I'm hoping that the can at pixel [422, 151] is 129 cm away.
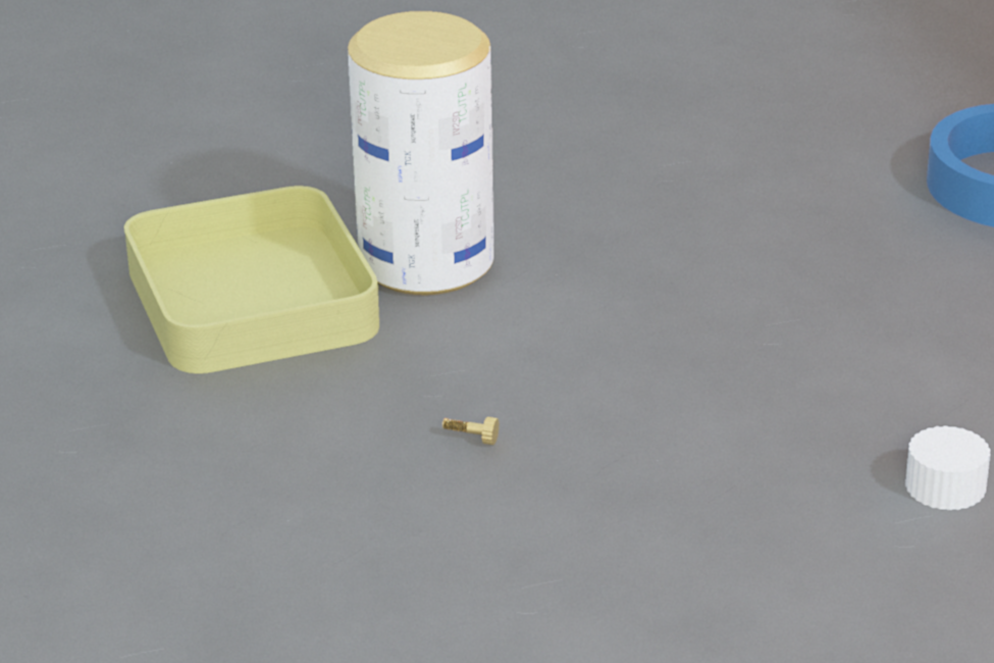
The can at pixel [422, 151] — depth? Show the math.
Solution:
Physical size ≈ 6.5 cm
Edge pixels: (354, 155), (491, 151)
Apparent size = √((491 − 354)² + (155 − 151)²) = 137 px
Focal length ≈ 2550 px
Distance from the camera = focal length × physical size ÷ apparent size = 2550 × 6.5 ÷ 137 = 121.0 cm
